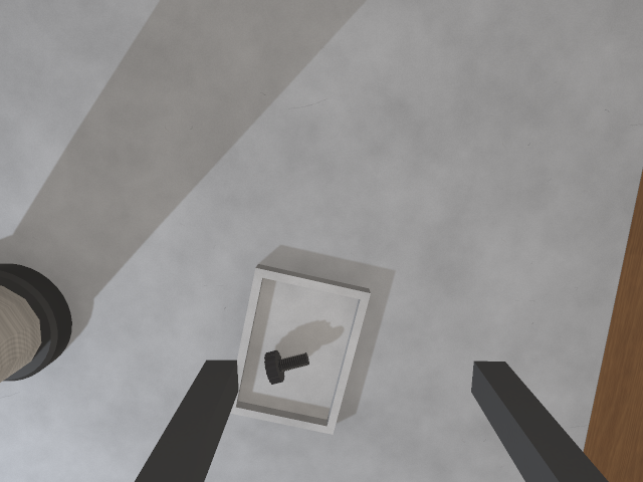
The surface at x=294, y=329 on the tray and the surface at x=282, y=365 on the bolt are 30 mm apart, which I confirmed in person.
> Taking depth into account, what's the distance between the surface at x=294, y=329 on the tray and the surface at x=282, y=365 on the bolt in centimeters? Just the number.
3
